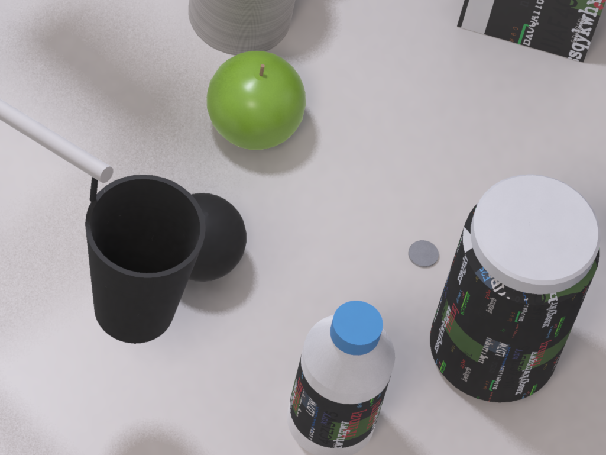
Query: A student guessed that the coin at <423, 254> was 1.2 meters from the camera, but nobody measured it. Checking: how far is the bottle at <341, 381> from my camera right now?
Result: 1.62 meters.
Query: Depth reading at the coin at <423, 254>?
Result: 1.78 meters.
